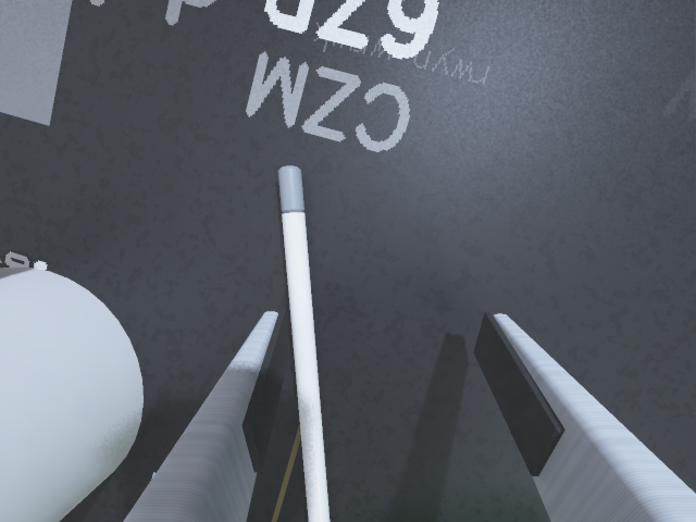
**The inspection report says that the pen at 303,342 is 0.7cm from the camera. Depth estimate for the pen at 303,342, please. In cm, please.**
That 0.7cm doesn't fit this picture. I'd estimate 10cm.

